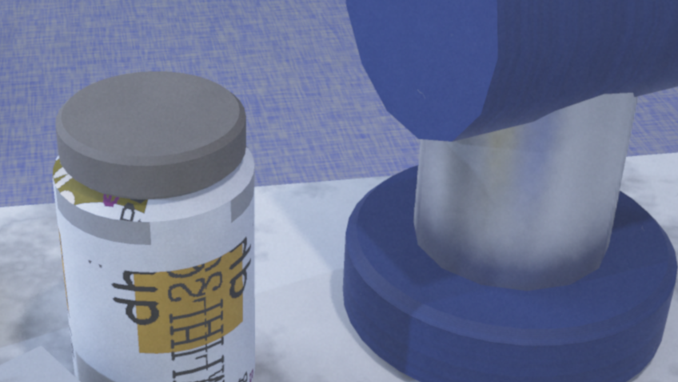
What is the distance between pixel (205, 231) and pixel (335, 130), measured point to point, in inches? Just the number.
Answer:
62.9
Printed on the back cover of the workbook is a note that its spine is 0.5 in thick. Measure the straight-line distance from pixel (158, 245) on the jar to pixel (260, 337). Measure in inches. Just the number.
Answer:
4.1
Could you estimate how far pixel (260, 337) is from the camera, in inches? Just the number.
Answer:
18
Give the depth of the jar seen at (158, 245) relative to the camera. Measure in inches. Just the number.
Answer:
14.4
